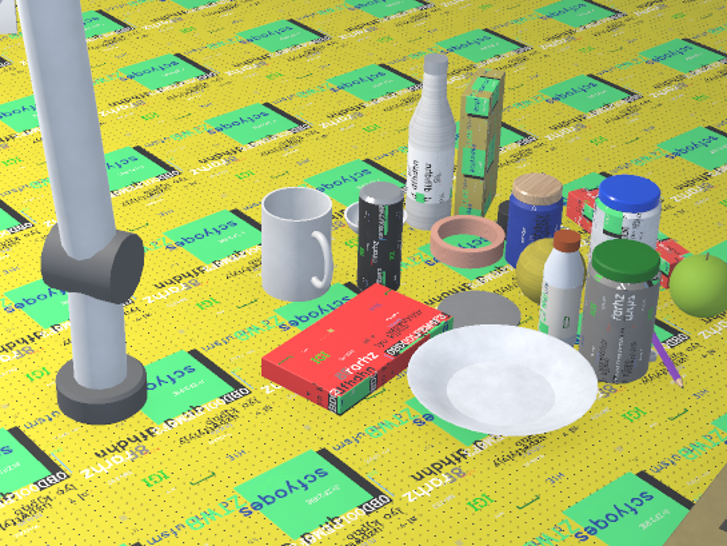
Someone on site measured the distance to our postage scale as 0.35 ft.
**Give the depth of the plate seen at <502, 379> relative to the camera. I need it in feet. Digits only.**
5.7

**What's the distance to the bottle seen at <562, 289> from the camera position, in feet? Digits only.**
5.8

